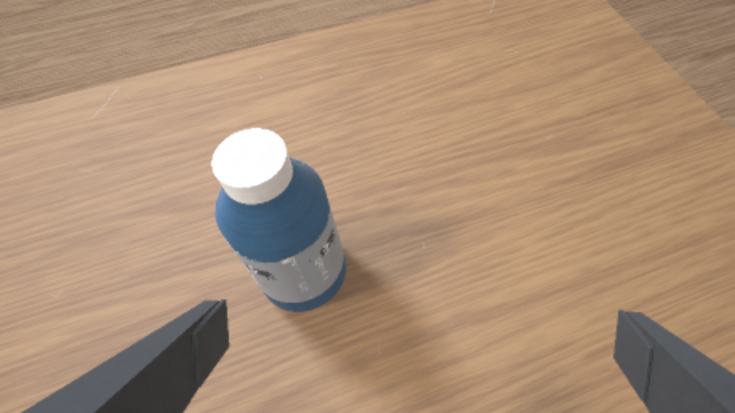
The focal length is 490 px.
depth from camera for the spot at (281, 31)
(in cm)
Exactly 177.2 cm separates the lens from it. 177.2 cm
